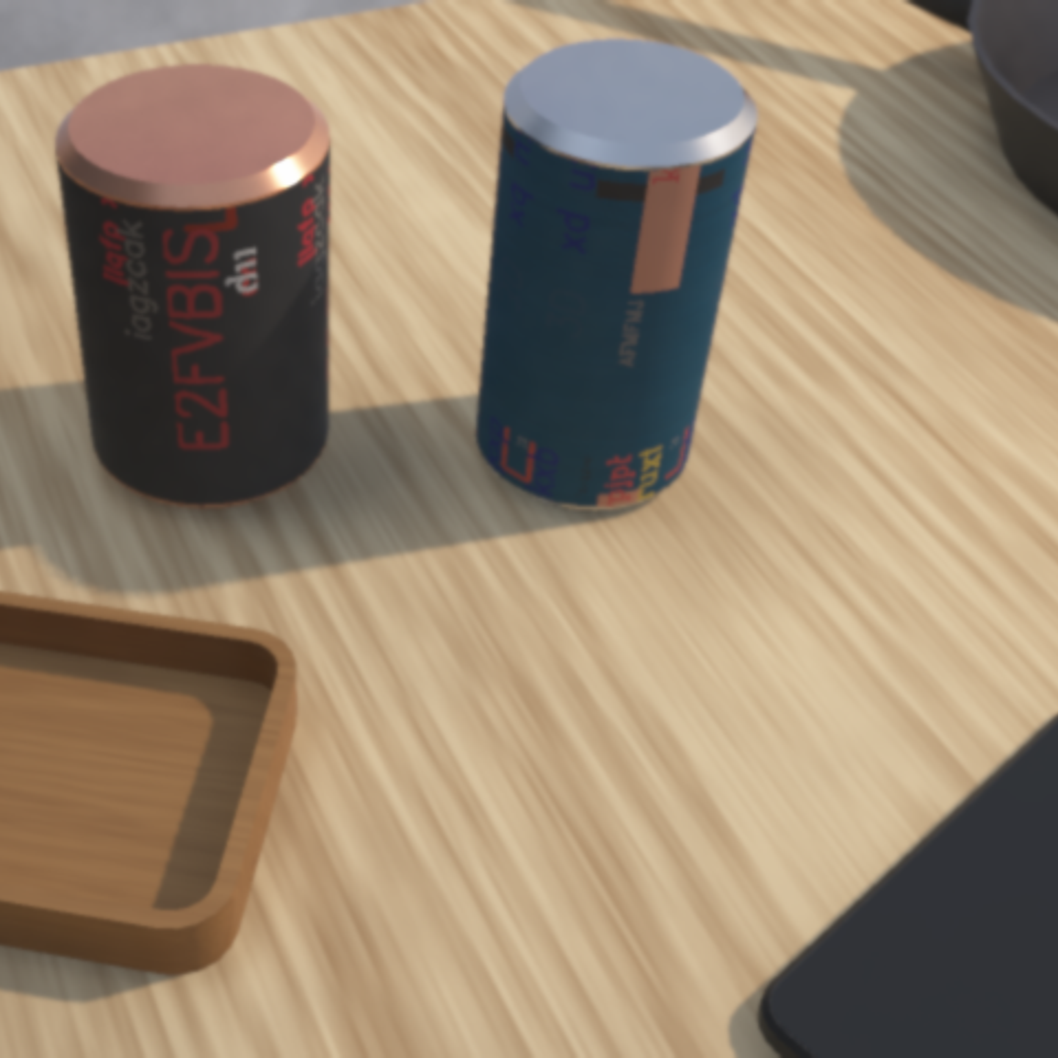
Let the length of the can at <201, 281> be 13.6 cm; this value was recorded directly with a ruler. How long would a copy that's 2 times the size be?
27.2 cm
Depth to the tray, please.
43.3 cm
